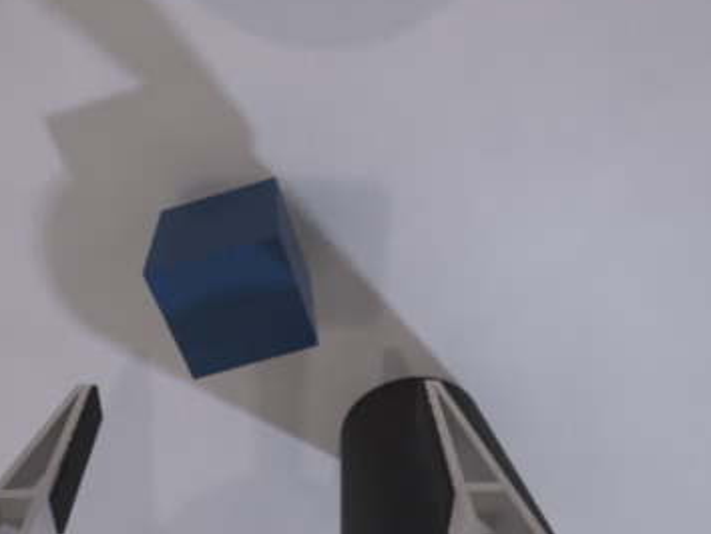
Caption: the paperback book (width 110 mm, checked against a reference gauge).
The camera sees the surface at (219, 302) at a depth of 149 mm.
